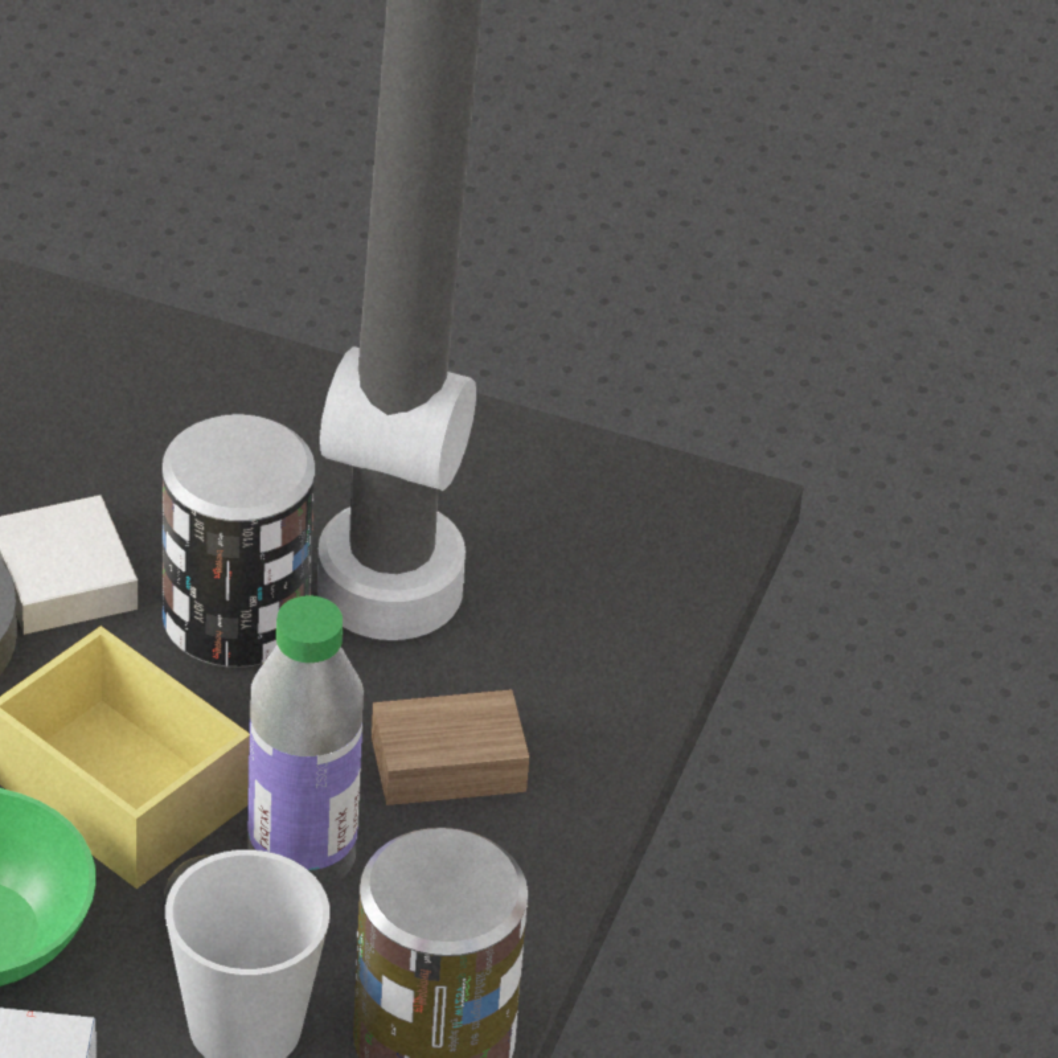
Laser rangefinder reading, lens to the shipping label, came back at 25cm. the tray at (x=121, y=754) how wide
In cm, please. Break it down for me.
Depth ≈ 210.3 cm
Endpoints: (23, 681), (215, 828)
Apparent size = √((215 − 23)² + (828 − 681)²) = 242 px
Focal length ≈ 4400 px
True size = depth × apparent size ÷ focal length = 210.3 × 242 ÷ 4400 = 11.6 cm
